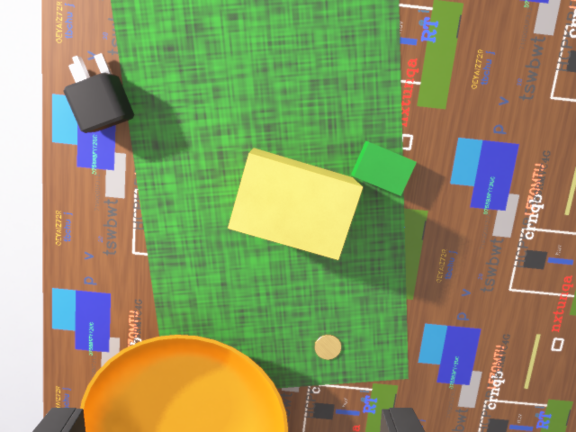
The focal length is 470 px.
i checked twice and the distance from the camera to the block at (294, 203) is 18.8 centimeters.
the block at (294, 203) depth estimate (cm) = 18.8
